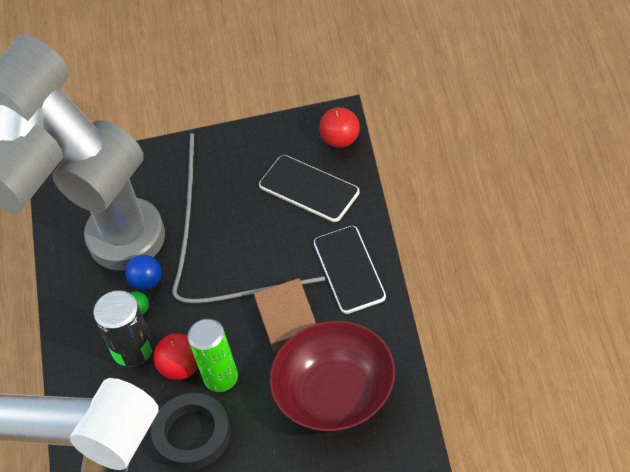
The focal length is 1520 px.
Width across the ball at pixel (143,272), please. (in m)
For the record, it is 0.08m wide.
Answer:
0.08
